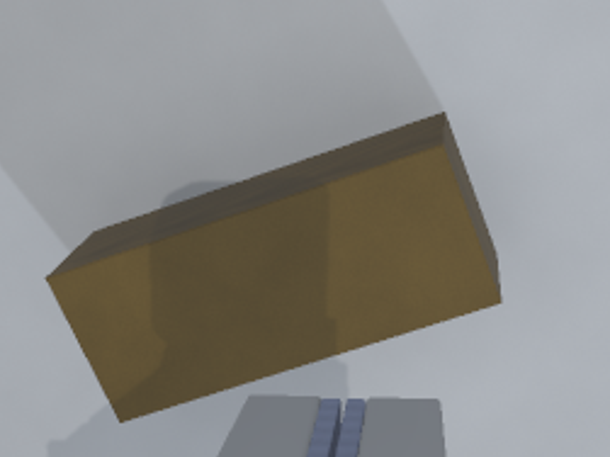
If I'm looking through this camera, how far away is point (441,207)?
About 239 millimetres.

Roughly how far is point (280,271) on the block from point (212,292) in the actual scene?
About 20 millimetres.

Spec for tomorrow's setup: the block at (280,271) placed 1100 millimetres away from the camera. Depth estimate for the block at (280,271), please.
About 253 millimetres.

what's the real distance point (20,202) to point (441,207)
About 135 millimetres.

